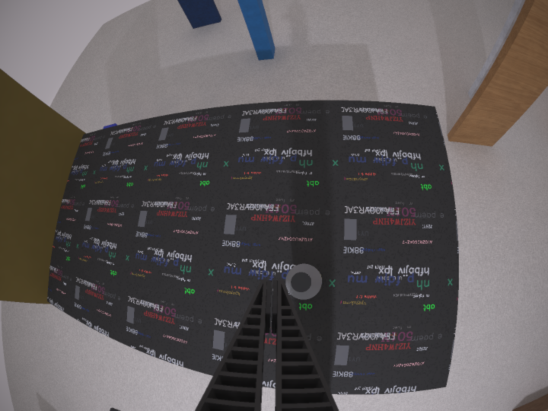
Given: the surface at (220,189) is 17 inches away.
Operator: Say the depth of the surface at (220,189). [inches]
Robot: The camera is separated from the surface at (220,189) by 17 inches.
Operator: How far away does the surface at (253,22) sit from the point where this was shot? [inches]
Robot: The camera sees the surface at (253,22) at a depth of 43 inches.
